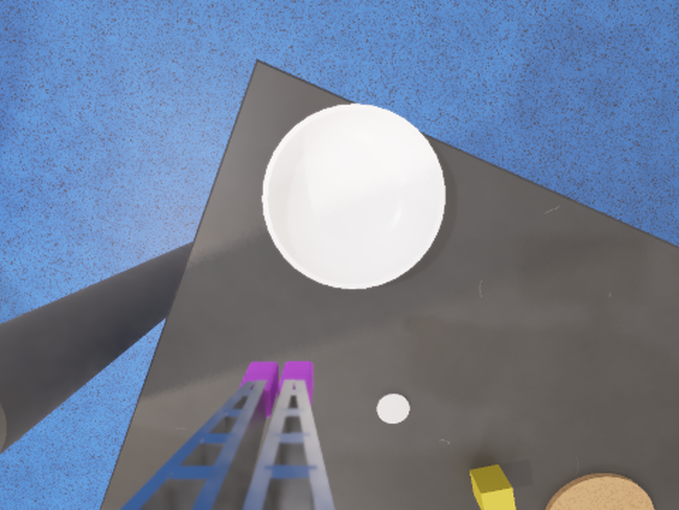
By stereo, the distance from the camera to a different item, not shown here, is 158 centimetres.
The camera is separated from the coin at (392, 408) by 28 centimetres.
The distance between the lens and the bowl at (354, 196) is 25 centimetres.
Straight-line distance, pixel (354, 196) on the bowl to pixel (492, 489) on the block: 23 centimetres.
